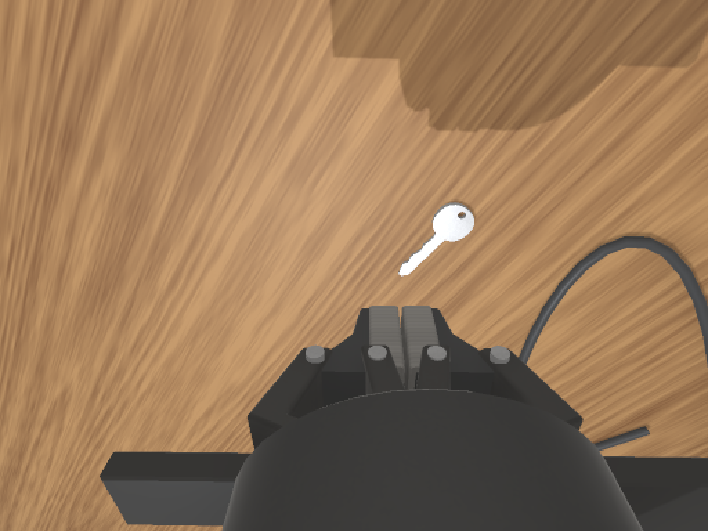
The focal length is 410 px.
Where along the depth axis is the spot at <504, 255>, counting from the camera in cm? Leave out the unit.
22
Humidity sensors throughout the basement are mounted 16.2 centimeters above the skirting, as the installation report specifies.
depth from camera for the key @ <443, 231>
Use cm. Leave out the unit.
21.2
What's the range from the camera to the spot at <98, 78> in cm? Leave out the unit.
18.8
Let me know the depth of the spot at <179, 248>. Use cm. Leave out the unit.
23.7
